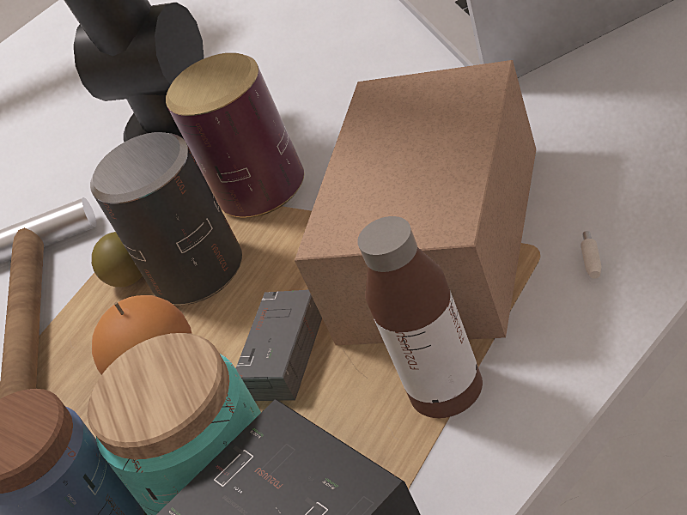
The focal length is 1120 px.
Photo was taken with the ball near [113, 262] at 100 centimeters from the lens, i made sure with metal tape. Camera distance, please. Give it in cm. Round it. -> 100
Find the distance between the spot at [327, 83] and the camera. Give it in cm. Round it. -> 118
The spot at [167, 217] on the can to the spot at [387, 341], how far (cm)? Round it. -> 25
